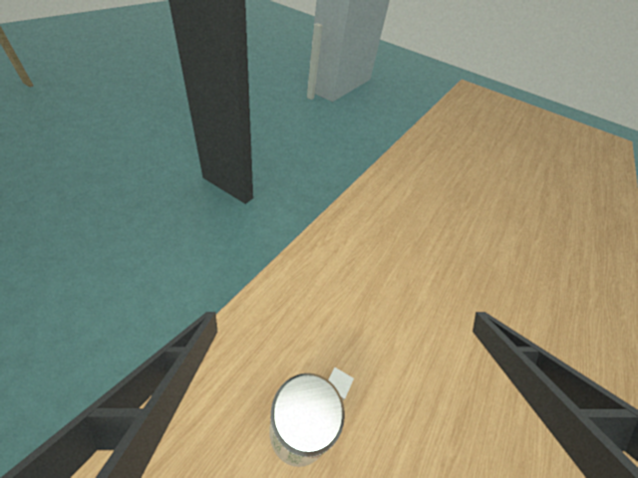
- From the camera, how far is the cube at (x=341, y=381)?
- ~40.4cm
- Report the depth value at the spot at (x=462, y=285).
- ~57cm
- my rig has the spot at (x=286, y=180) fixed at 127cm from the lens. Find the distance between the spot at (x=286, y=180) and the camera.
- 127cm
